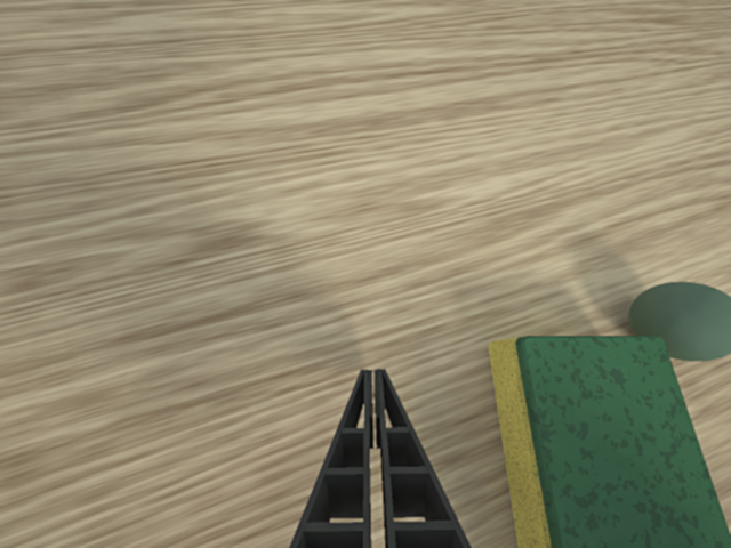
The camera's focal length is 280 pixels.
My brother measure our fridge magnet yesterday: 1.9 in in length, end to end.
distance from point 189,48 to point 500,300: 10.1 in
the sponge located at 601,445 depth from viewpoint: 4.3 in
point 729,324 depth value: 4.8 in
